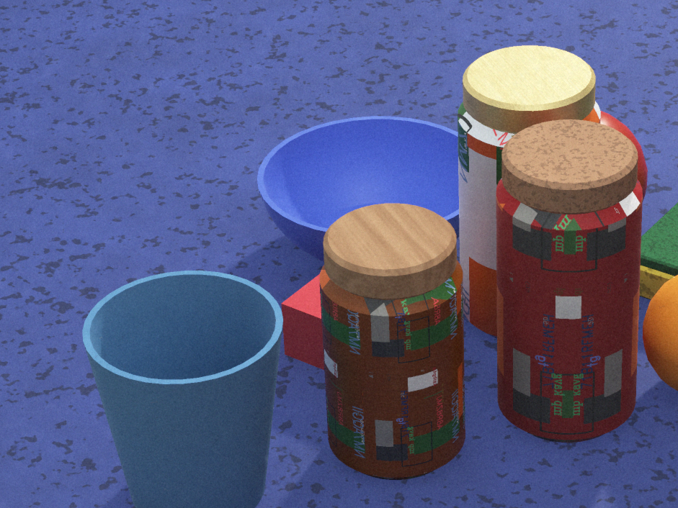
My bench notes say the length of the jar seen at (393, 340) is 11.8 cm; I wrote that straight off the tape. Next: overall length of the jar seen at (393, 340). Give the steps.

True size = 11.8 cm (your figure)
So the length is 11.8 cm.
